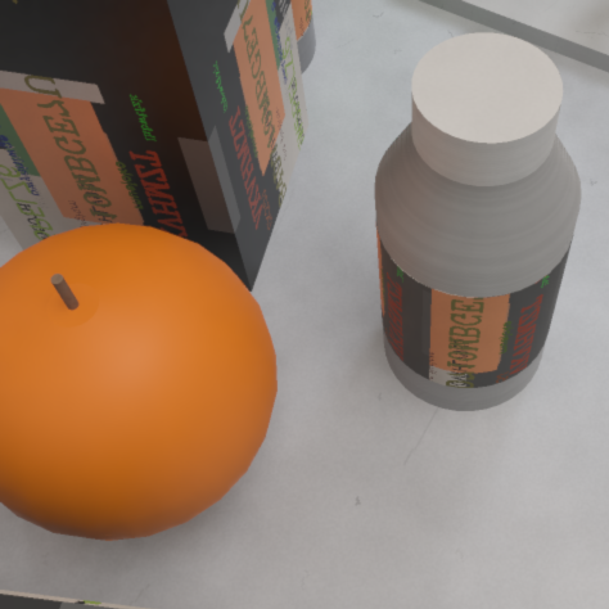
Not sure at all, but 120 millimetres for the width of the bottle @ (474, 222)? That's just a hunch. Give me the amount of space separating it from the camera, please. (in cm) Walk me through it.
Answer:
Real size: about 4.5 cm
Edge pixels: (375, 198), (570, 244)
Apparent size = sqrt((570 - 375)^2 + (244 - 198)^2) = 200 px
Focal length: about 900 px
Depth = focal length * real size / apparent size = 900 * 4.5 / 200 = 20.2 cm
